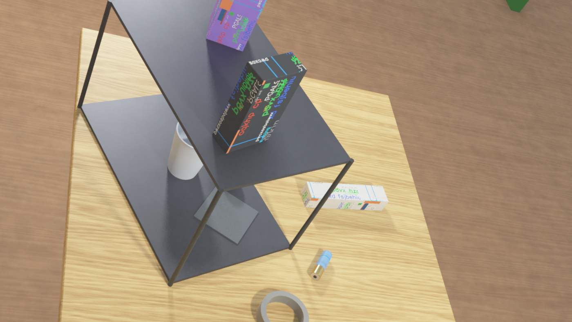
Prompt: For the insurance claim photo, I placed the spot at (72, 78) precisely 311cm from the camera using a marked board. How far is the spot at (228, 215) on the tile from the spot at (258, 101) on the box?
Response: 48cm

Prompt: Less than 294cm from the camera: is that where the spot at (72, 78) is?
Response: Nope.

